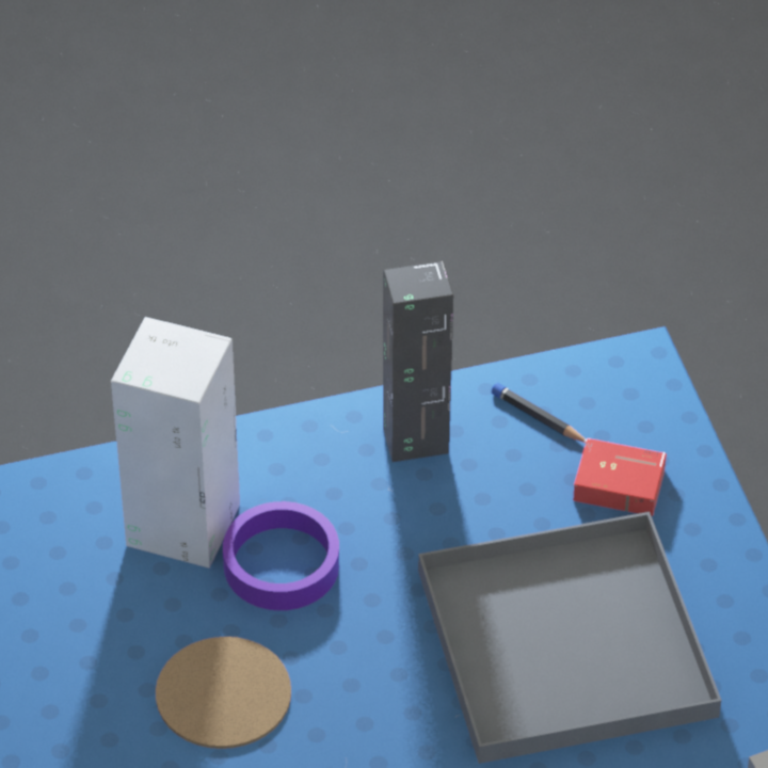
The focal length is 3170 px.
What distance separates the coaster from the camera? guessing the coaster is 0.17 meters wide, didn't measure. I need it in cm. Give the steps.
Real size ≈ 10.3 cm
Edge pixels: (156, 692), (290, 692)
Size in pixels = 290 - 156 = 134 px
Depth = focal length · real size / size in pixels = 3170 · 10.3 / 134 = 243.7 cm
